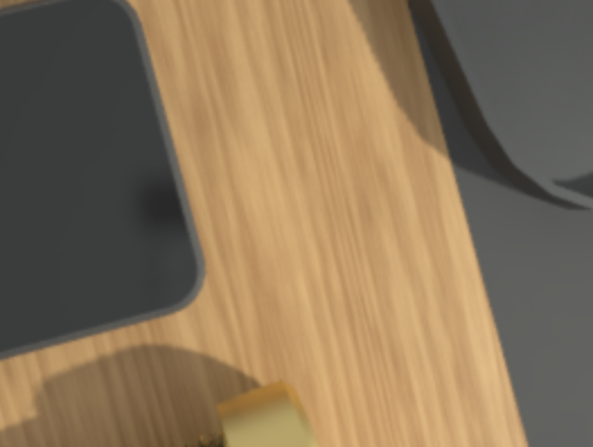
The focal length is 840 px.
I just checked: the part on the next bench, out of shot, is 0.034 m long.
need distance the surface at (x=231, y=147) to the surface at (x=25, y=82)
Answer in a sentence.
It comes to 0.049 m.
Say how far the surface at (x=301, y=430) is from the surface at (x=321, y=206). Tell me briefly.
Straight line: 0.057 m.
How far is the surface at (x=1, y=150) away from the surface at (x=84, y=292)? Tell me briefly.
roughly 0.037 m
